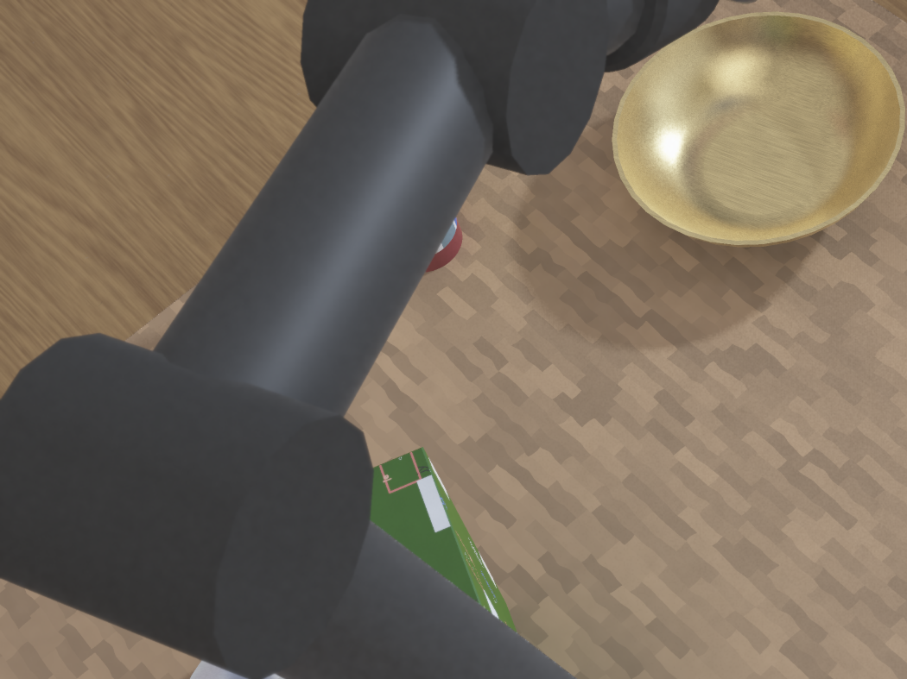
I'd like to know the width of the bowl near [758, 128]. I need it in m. 0.18 m
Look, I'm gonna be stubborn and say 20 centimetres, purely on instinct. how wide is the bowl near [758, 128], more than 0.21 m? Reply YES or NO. NO
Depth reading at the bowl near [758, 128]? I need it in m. 1.21 m
